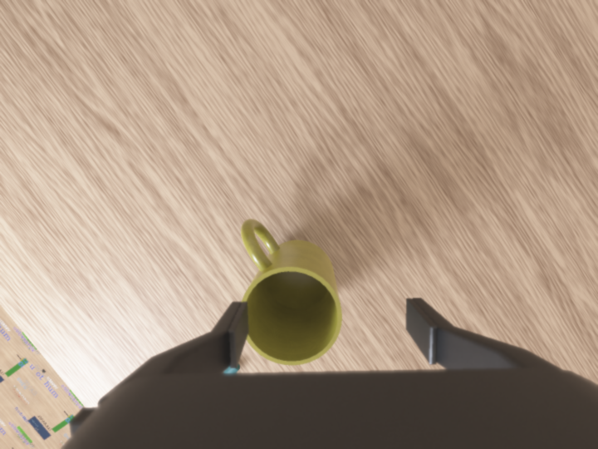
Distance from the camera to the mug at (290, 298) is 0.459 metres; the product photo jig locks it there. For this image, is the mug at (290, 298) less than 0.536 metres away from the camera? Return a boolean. true
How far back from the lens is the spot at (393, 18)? about 0.413 metres
